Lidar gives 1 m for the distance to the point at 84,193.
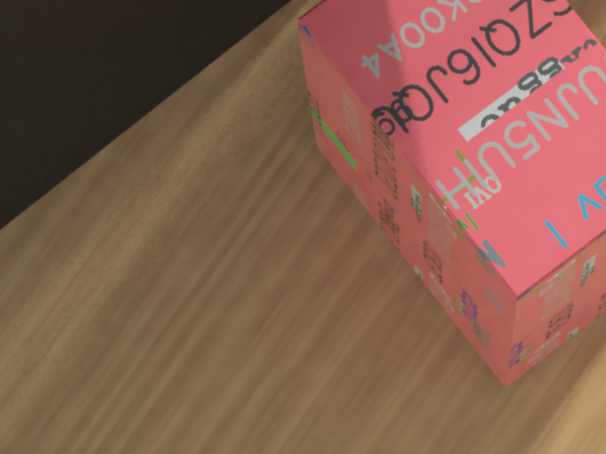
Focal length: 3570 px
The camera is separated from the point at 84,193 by 1 m.
